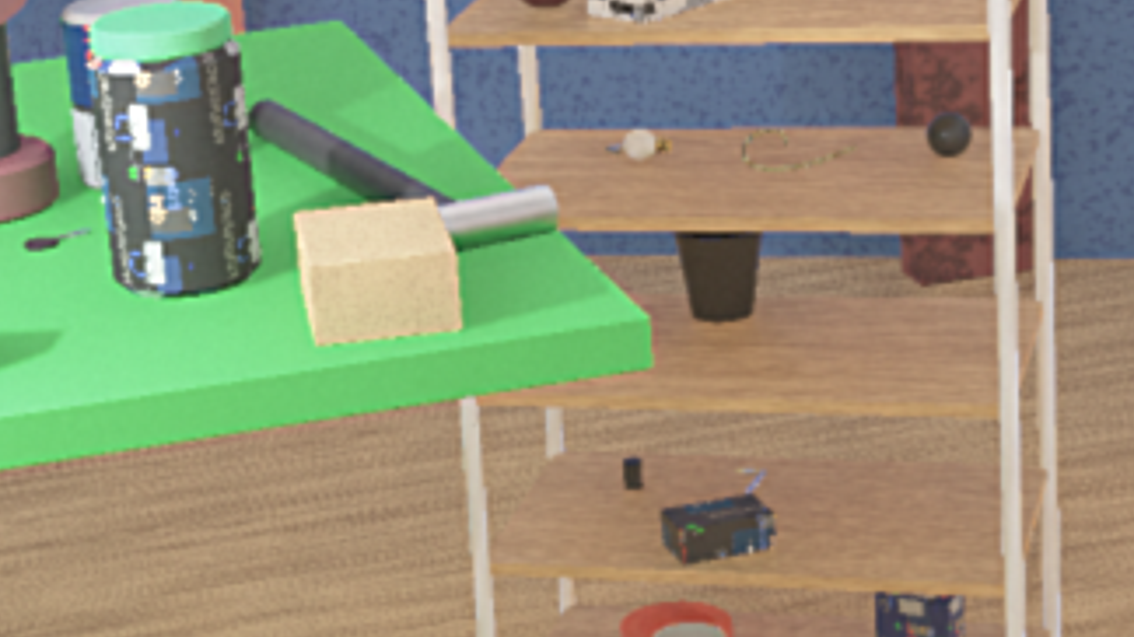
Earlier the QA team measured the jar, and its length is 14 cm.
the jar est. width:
7 cm
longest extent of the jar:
14 cm
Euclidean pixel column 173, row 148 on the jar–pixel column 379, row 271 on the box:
13 cm
